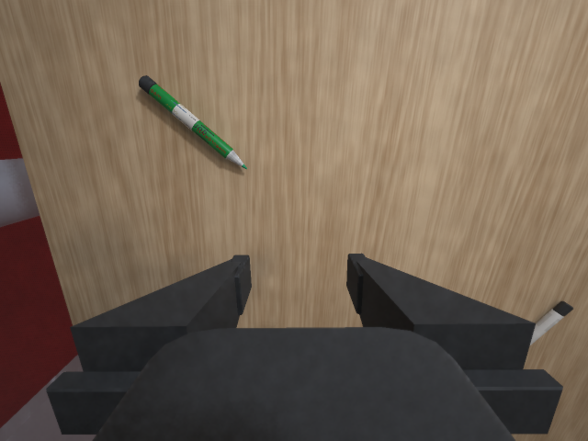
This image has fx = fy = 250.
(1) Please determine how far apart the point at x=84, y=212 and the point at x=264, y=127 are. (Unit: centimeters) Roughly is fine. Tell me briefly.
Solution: Close to 18 cm.
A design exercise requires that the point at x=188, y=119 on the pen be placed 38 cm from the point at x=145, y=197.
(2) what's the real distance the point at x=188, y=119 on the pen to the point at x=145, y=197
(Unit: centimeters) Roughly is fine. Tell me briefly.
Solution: Roughly 8 cm.
